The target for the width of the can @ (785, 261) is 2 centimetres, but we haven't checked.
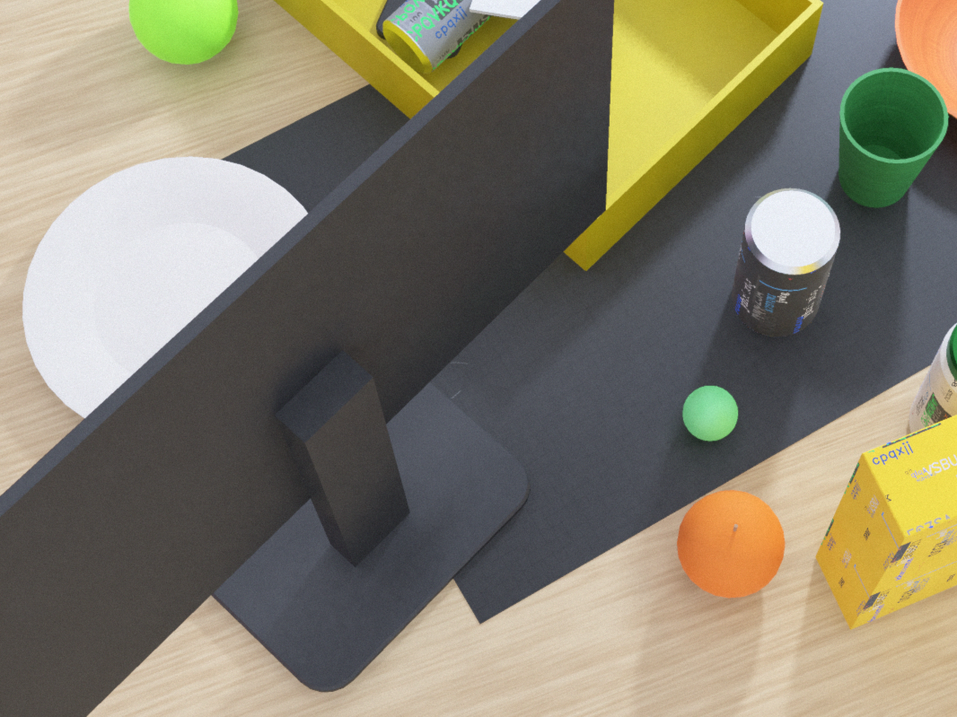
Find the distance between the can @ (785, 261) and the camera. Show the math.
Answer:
Physical size ≈ 6.3 cm
Endpoints: (740, 251), (829, 273)
Apparent size = √((829 − 740)² + (273 − 251)²) = 92 px
Focal length ≈ 1880 px
Distance from the camera = focal length × physical size ÷ apparent size = 1880 × 6.3 ÷ 92 = 128.7 cm
